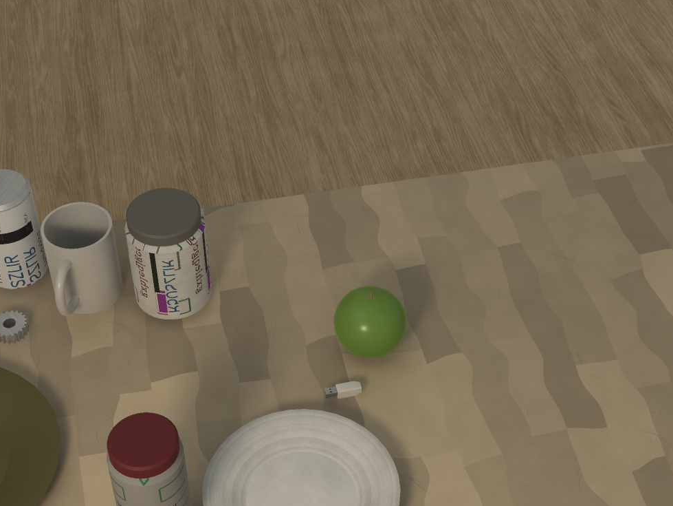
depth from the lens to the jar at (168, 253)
1191 millimeters
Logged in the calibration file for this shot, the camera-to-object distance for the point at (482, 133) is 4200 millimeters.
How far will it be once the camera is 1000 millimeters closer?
3200 millimeters
